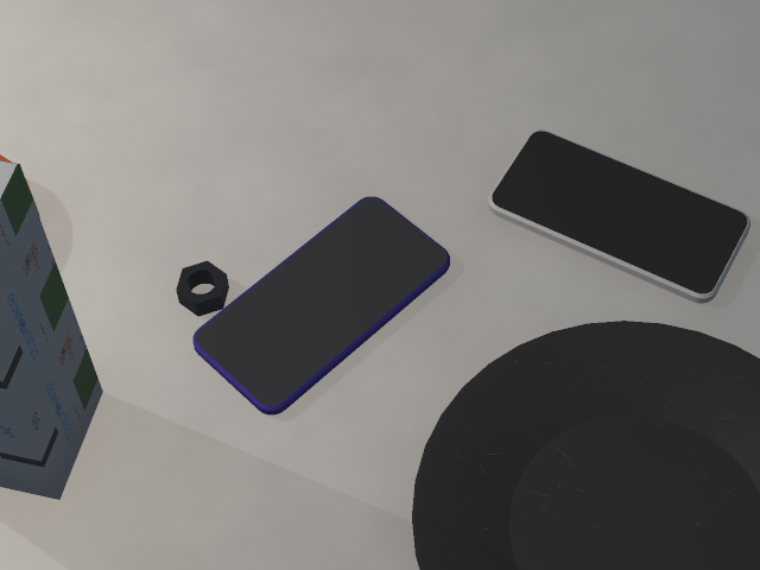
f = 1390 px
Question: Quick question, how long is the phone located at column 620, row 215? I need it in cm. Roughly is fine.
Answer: 14 cm

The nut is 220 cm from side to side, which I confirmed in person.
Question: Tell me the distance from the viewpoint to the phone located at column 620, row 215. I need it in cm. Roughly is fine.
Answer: 81 cm

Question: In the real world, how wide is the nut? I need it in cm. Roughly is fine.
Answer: 220 cm can't be right. It looks like about 3 cm.

